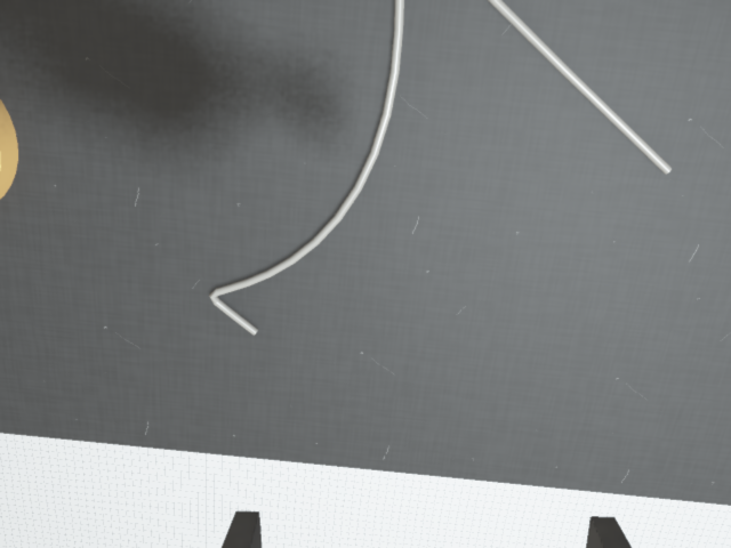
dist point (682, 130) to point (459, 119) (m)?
0.113 m
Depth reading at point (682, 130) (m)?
0.337 m
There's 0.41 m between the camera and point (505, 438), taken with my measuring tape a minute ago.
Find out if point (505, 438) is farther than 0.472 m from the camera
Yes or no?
no
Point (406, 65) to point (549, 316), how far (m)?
0.161 m
